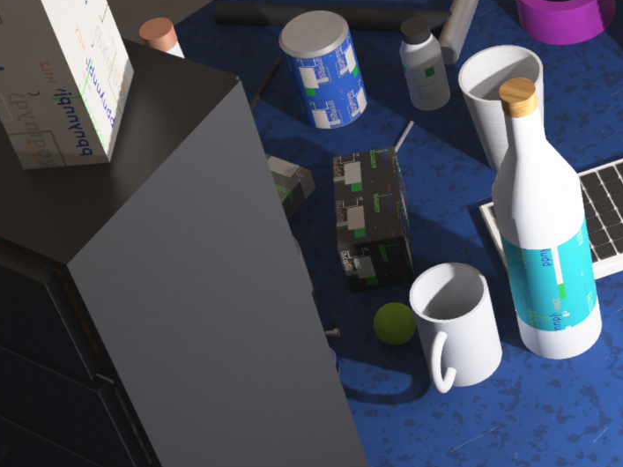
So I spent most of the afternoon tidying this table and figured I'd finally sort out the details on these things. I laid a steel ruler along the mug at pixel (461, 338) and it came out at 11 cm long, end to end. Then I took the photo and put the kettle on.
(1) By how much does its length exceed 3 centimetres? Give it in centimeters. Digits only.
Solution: 8
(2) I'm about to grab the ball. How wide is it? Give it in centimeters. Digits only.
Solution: 3.8
